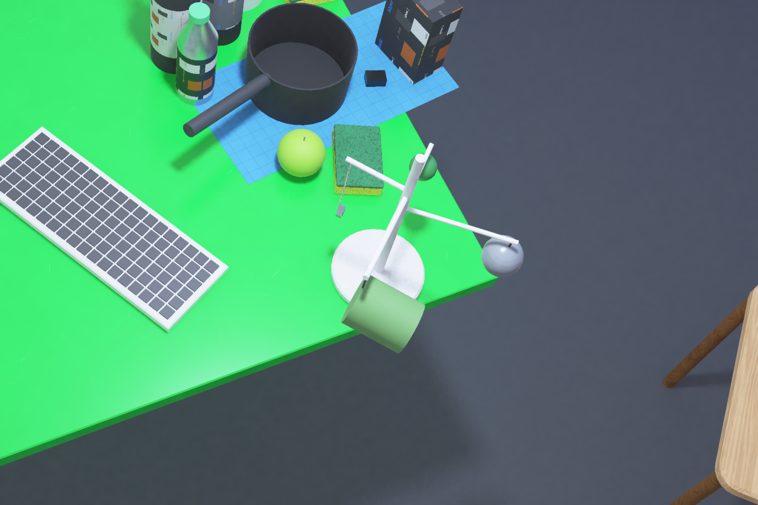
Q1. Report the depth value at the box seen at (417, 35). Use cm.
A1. 177 centimeters.

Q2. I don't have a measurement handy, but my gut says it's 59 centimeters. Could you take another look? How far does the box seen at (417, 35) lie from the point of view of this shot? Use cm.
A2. 177 centimeters.

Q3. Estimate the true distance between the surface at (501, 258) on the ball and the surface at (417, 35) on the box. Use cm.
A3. 46 centimeters.

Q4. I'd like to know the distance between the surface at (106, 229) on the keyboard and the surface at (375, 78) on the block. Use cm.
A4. 50 centimeters.

